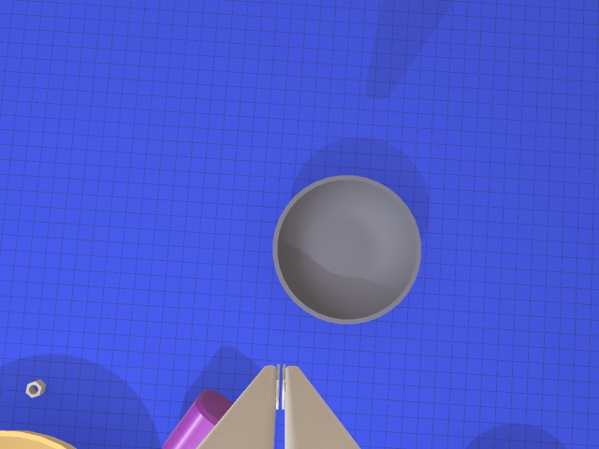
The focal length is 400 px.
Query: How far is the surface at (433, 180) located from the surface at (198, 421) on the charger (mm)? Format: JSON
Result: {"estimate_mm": 219}
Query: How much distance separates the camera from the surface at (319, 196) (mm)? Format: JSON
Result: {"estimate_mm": 264}
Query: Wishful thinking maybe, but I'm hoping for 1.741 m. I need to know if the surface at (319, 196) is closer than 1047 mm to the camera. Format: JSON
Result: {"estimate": true}
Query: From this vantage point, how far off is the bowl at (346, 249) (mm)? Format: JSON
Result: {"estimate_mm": 274}
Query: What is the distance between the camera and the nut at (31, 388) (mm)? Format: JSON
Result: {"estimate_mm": 269}
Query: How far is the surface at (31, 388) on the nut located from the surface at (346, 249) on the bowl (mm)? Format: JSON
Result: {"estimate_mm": 235}
